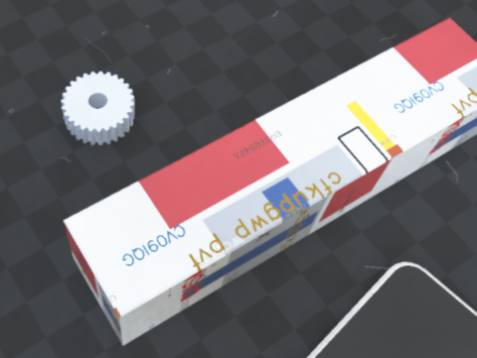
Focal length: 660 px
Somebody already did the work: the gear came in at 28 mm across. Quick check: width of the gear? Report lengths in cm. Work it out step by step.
Physical span = 2.8 cm (given)
Answer: 2.8 cm
